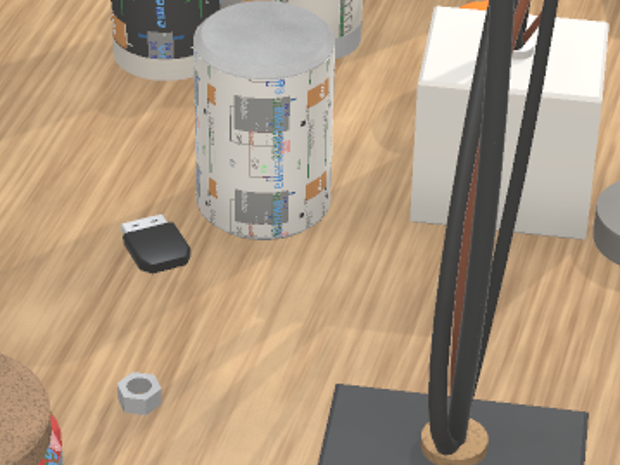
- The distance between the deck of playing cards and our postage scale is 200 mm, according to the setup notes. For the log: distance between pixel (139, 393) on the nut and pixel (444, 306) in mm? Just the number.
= 264
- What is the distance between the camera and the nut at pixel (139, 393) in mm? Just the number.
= 1067
